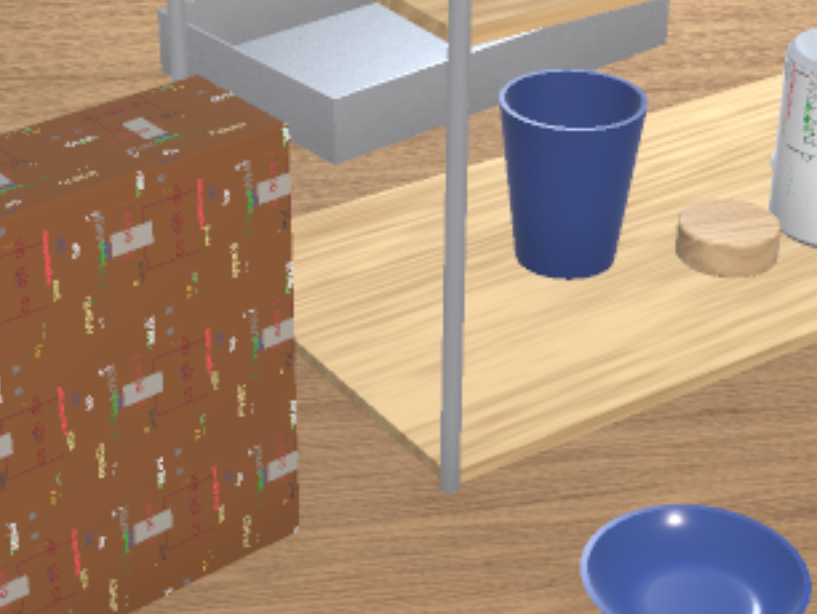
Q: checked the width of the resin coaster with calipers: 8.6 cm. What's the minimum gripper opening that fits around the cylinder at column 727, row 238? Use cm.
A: Around 5.5 cm
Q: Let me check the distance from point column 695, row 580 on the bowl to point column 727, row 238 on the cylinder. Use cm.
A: Around 26.7 cm
